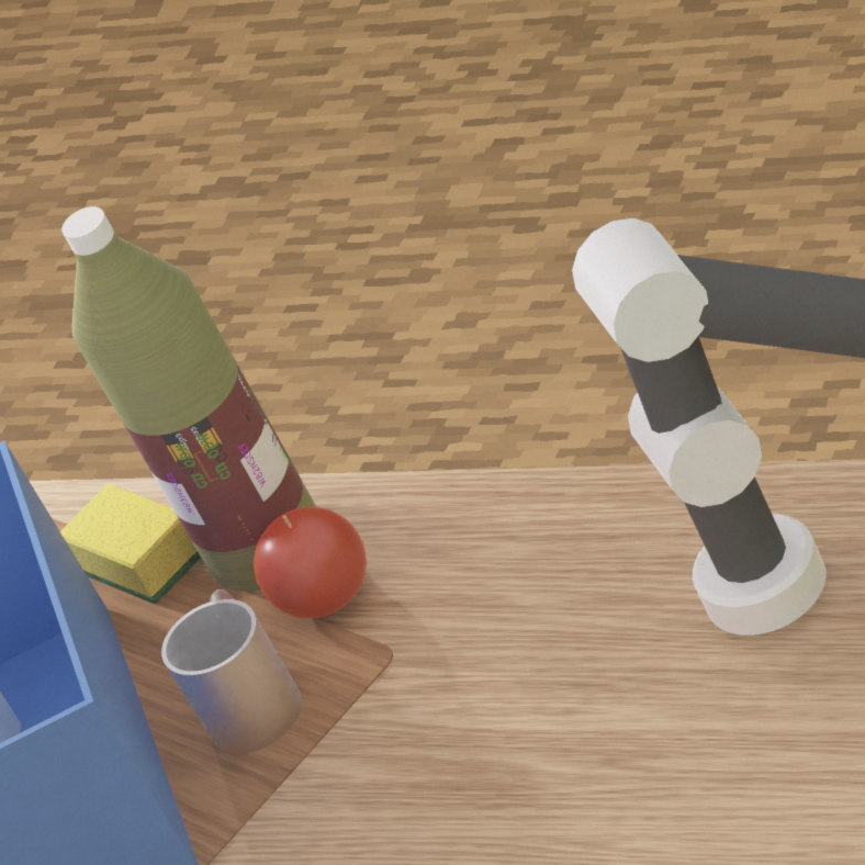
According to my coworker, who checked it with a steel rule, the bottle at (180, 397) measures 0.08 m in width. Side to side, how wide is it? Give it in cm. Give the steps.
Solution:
Actual size = 8.0 cm (your figure)
So the width is 8.0 cm.
